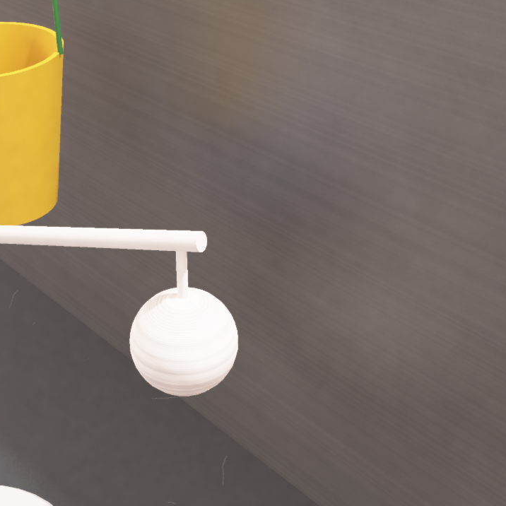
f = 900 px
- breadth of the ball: 3.8 centimetres
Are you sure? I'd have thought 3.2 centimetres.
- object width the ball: 3.8 centimetres
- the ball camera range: 31.1 centimetres
